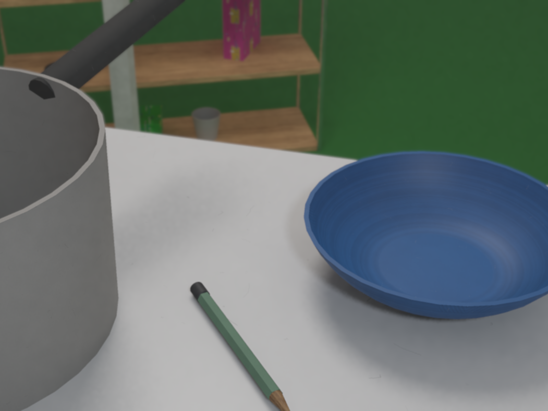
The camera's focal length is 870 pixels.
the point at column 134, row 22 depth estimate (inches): 22.3
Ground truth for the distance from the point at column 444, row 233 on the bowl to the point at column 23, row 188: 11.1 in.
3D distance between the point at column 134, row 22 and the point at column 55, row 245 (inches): 8.1
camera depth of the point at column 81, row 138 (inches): 20.3
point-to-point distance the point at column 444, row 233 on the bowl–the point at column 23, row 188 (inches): 11.1
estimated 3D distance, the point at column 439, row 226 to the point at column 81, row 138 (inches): 9.6
